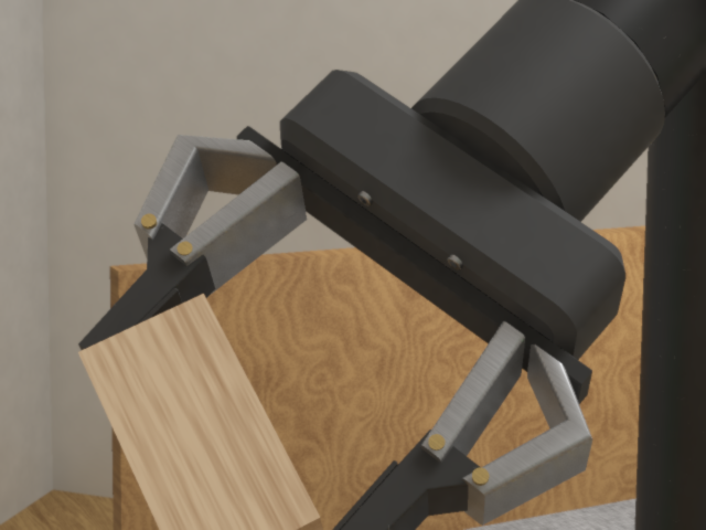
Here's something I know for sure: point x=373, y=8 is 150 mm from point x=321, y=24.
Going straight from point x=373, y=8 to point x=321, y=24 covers 150 mm.
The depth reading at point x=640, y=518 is 765 mm.
